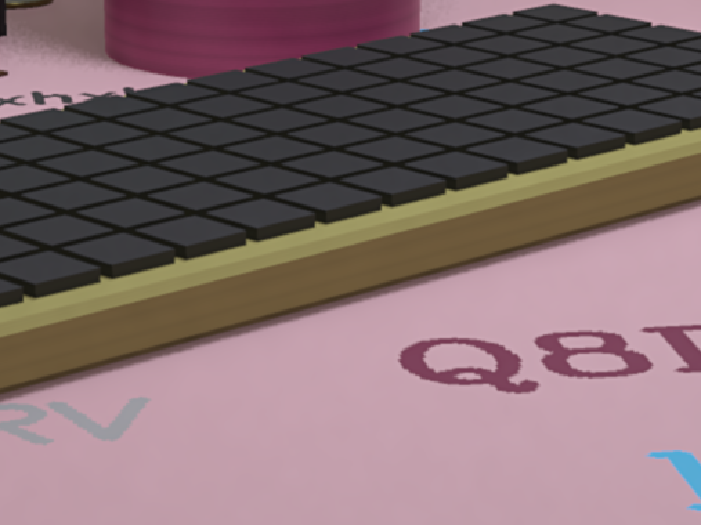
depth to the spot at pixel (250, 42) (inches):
33
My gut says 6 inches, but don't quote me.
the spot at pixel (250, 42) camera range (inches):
33
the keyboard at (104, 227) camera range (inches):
25
